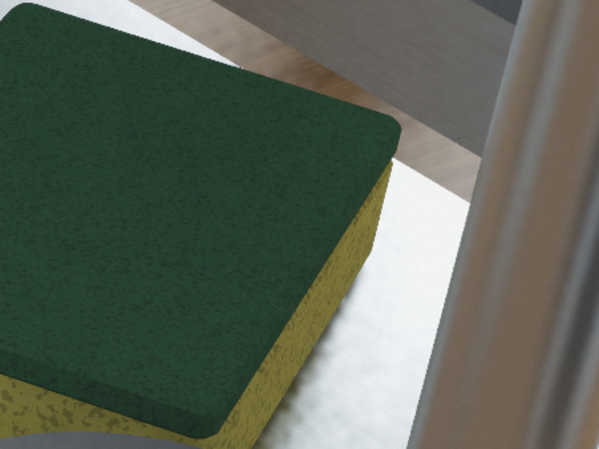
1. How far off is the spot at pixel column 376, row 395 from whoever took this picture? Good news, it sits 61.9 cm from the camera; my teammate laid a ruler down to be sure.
61.9 cm.
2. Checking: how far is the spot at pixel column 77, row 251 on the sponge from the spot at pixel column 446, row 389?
About 23.9 cm.
